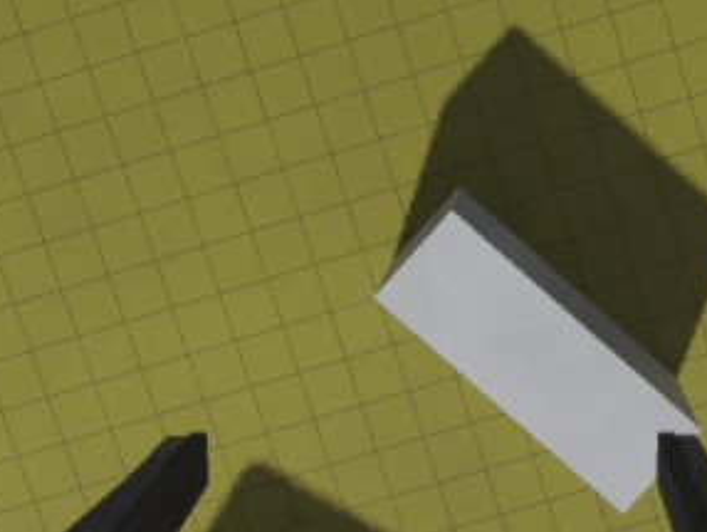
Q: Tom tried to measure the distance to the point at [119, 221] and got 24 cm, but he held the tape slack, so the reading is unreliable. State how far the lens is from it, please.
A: ~21 cm.
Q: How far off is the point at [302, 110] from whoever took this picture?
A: ~20 cm.
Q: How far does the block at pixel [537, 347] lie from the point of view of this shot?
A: ~17.6 cm.
